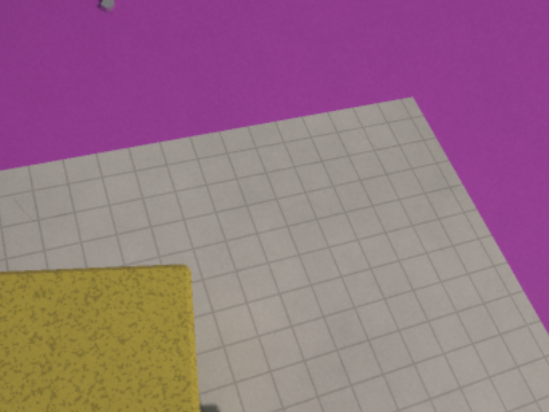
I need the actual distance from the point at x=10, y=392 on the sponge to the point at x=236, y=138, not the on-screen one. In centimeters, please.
From the point at x=10, y=392 on the sponge to the point at x=236, y=138 it is 13.9 cm.
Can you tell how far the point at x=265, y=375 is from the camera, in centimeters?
The point at x=265, y=375 is at a depth of 19.7 cm.
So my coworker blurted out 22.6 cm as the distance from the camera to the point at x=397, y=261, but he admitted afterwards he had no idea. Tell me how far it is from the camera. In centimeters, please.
The point at x=397, y=261 is at a depth of 23.1 cm.
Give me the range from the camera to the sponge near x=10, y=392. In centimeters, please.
The sponge near x=10, y=392 has a depth from the camera of 14.7 cm.
